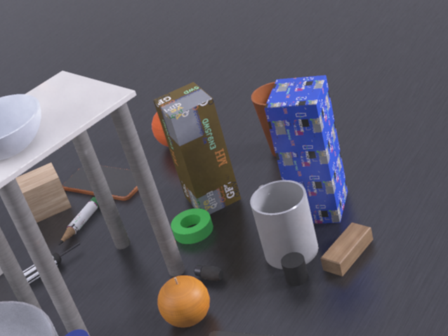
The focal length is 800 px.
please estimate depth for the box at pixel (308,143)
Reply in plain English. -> That's 106.8 cm.
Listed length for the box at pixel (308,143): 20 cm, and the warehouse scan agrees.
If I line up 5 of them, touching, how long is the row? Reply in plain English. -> That would be 100 cm.
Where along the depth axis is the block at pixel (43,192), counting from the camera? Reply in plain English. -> It's 124.7 cm away.
